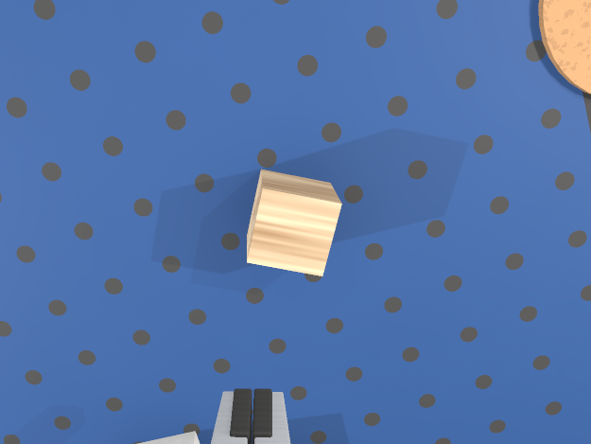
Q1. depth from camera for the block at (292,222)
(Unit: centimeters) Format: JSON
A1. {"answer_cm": 23.5}

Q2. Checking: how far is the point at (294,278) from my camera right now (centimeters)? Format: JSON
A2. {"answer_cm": 28.2}

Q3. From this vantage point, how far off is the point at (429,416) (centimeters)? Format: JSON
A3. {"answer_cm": 31.6}

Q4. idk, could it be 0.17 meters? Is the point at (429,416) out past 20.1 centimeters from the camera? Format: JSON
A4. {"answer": true}

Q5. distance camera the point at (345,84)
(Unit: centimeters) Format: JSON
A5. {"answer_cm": 25.2}

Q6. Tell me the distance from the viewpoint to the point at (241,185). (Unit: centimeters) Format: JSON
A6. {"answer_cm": 26.3}

